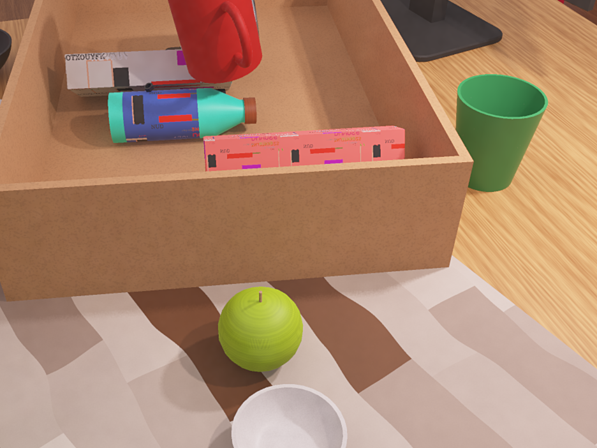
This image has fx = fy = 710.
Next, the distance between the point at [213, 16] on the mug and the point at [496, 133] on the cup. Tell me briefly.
Close to 301 mm.
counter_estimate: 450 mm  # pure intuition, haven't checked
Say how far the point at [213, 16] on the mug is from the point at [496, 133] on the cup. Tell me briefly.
About 301 mm apart.
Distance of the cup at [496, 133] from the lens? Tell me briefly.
Roughly 707 mm.
